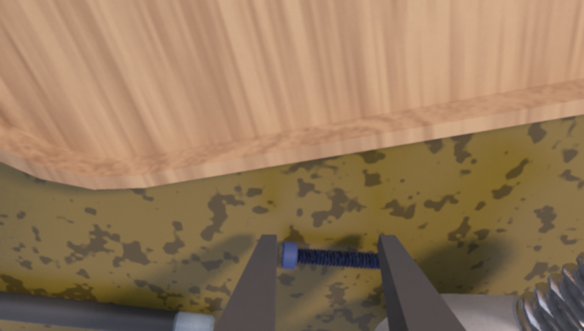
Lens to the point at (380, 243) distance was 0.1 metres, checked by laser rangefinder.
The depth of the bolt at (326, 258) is 0.11 metres.
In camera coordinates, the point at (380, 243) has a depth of 0.1 metres.
